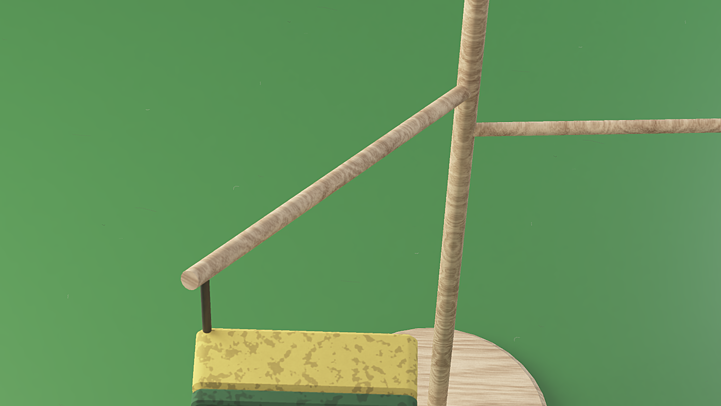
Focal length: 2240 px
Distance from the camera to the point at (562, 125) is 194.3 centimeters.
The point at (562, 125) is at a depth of 194.3 centimeters.
